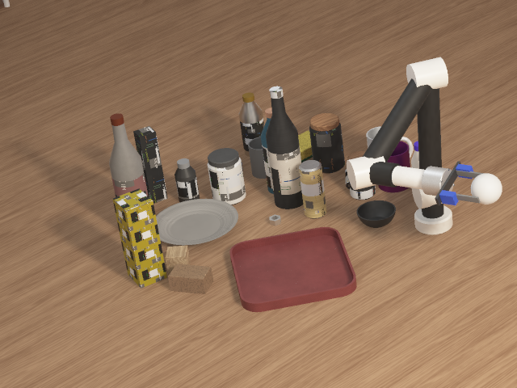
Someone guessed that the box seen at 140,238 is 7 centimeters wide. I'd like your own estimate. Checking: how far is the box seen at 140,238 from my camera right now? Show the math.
True span ≈ 8.8 cm
Opposite edges: (121, 242), (158, 234)
Span in pixels = √((158 - 121)² + (242 - 234)²) = 38 px
Focal length ≈ 1410 px
Distance = focal length × true span / span in pixels = 1410 × 8.8 / 38 = 326.5 cm
